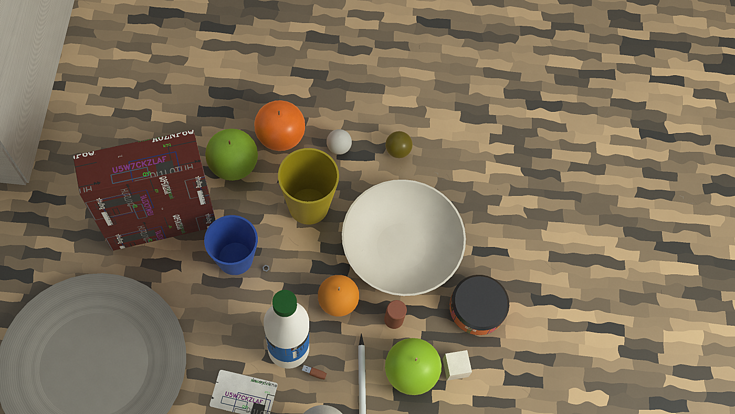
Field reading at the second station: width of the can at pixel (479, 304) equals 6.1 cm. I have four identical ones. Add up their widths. Going by the figure you gave, it's 24.4 cm.
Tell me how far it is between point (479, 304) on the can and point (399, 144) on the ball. It comes to 20.2 cm.
